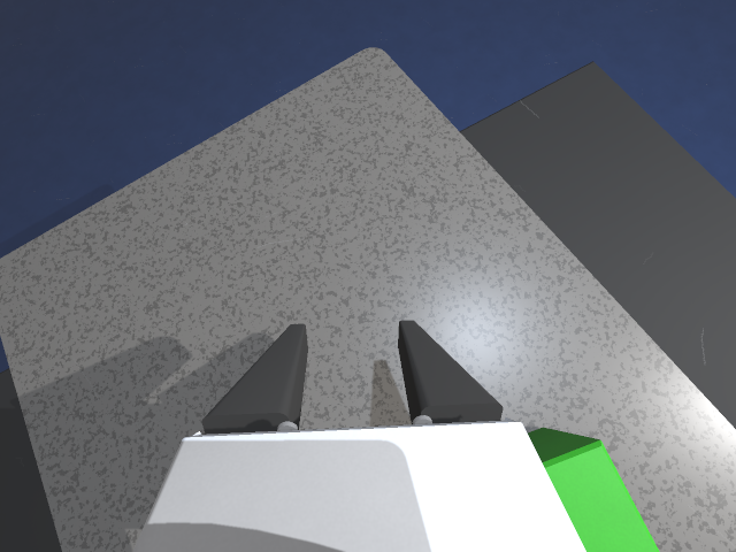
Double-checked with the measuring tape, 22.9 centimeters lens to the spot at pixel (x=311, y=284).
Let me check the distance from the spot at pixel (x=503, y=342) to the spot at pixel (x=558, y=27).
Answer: 129.5 centimeters
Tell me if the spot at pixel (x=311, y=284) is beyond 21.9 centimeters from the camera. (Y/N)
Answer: Y
